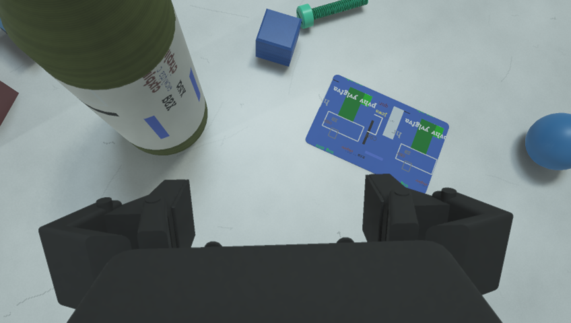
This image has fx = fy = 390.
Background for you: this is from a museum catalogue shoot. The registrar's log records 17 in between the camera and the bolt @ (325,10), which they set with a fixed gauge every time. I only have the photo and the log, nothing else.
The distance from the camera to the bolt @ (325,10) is 17 in.
